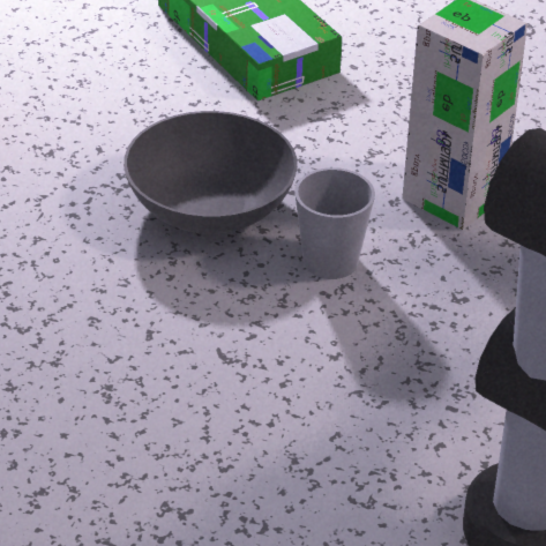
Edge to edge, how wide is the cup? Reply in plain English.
That'd be about 0.06m.
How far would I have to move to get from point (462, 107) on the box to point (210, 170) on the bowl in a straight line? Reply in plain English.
Looks like 0.27m.
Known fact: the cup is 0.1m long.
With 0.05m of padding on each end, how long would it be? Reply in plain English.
That comes to 0.2m.
